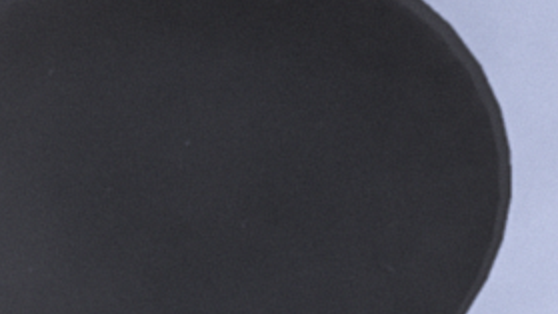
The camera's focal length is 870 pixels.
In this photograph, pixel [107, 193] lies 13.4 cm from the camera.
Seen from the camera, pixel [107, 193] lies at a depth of 13.4 cm.
